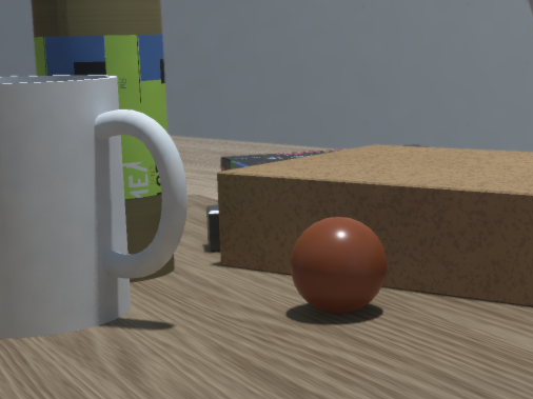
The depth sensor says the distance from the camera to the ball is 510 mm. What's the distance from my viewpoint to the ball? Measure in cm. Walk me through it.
Distance: about 51.0 cm (your figure)
There's nothing to calculate: the depth is 51.0 cm.
